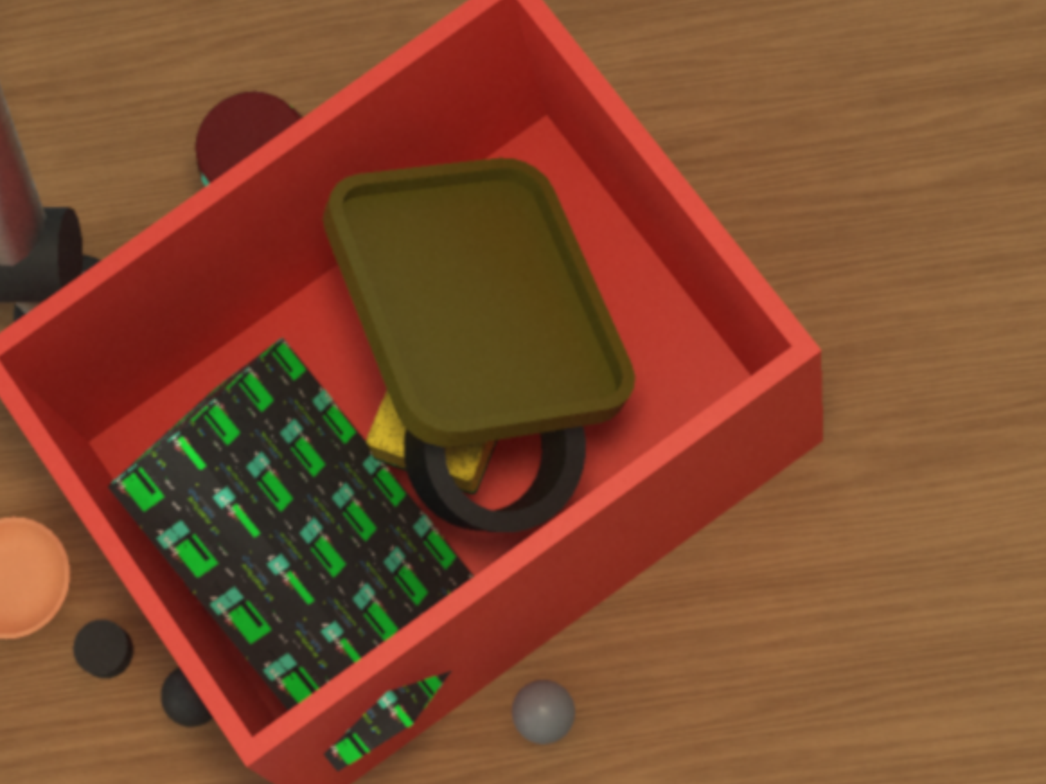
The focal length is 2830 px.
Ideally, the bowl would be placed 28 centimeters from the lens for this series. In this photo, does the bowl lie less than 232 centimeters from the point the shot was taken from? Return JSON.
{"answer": true}
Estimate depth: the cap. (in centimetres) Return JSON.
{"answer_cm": 183}
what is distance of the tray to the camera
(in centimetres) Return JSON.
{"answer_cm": 171}
